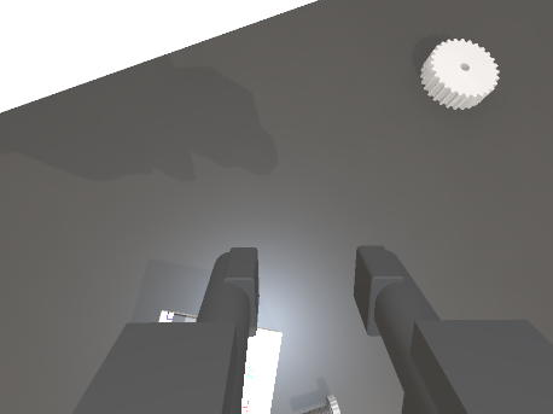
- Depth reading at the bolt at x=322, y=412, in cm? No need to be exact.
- 17 centimeters.
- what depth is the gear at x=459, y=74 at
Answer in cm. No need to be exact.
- 23 centimeters.
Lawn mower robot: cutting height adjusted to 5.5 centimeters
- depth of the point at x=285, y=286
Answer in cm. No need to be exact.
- 20 centimeters.
